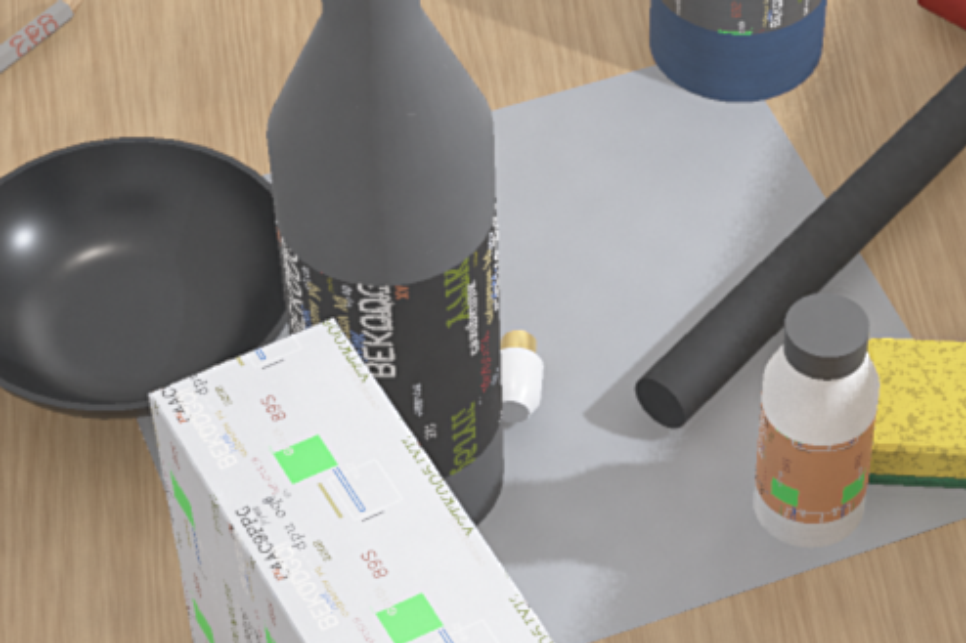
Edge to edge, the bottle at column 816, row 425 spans 4cm.
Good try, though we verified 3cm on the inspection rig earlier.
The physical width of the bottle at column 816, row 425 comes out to 3cm.
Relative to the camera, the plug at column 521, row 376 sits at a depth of 82cm.
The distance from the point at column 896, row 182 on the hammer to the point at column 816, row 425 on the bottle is 13cm.
